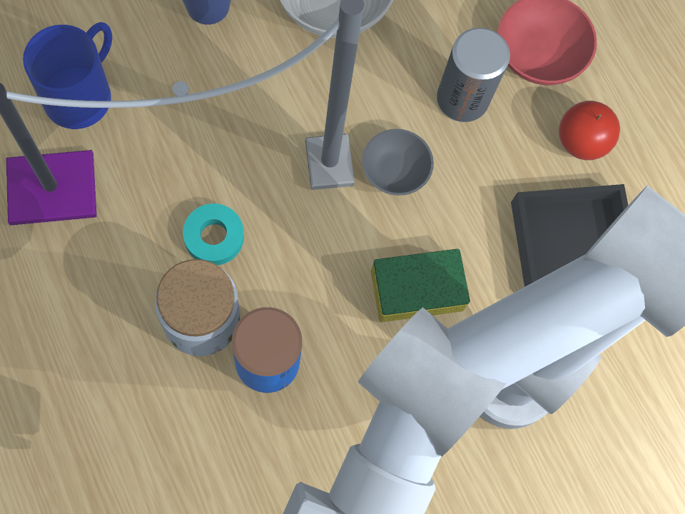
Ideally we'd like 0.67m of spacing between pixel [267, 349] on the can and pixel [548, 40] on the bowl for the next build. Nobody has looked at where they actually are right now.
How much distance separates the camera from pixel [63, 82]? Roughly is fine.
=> 1.25m
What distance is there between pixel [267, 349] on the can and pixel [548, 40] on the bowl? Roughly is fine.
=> 0.56m
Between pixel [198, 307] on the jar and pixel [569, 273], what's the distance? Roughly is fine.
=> 0.45m
